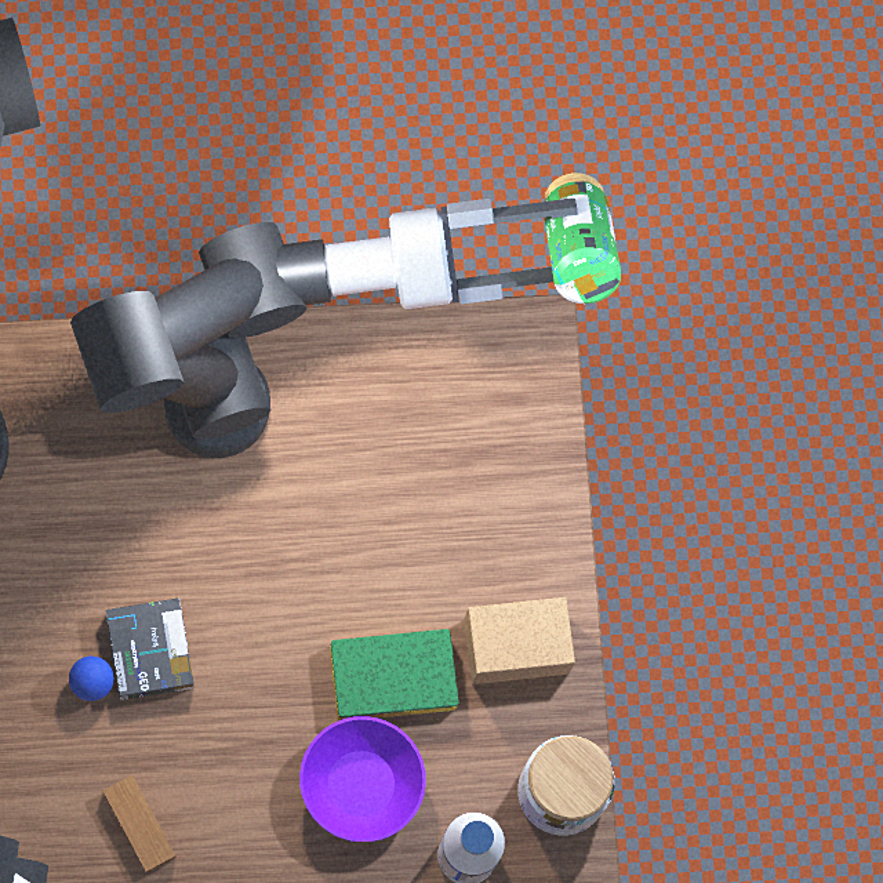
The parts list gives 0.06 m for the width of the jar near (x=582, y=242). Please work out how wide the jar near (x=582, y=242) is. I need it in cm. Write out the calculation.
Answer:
Real span ≈ 6.0 cm (your figure)
No estimate is needed, so the answer is 6.0 cm.
